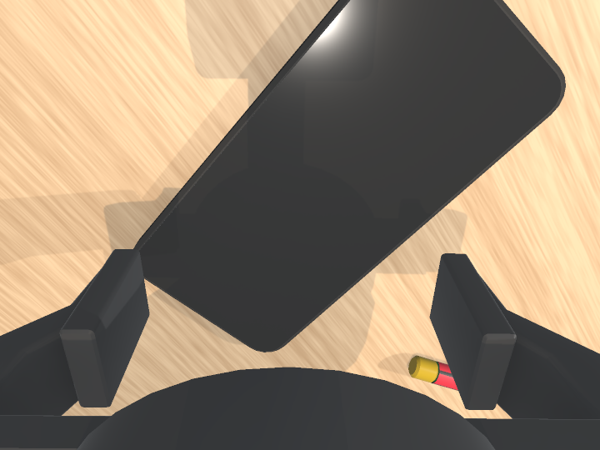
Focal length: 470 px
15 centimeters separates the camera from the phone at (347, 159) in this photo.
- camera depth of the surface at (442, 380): 19.3 centimeters
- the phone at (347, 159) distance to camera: 15 centimeters
